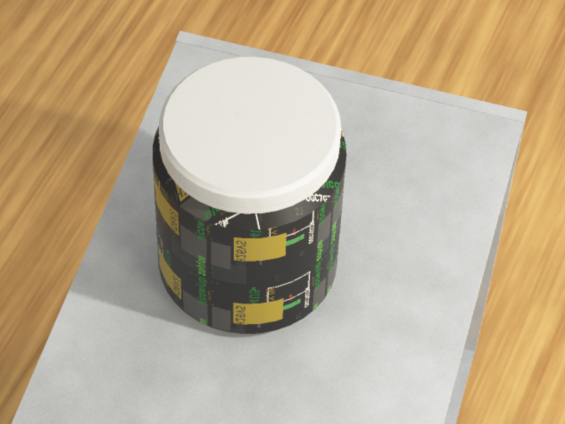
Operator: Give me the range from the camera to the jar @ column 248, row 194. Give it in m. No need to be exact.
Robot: 0.75 meters
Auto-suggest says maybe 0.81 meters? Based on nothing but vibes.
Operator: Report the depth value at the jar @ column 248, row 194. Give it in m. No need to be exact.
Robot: 0.75 meters
